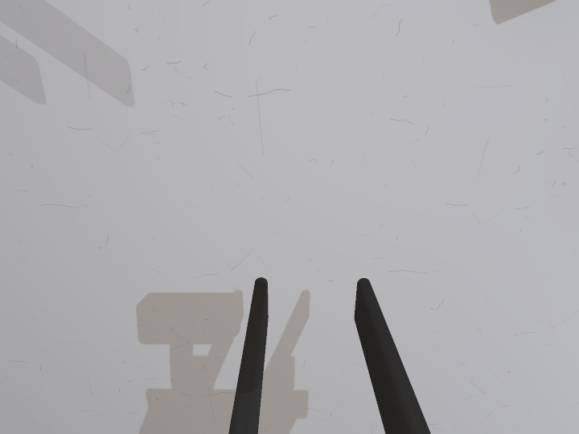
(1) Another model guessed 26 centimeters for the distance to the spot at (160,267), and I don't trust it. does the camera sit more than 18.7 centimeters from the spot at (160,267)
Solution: yes
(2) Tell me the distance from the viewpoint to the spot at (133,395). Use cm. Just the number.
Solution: 27.4
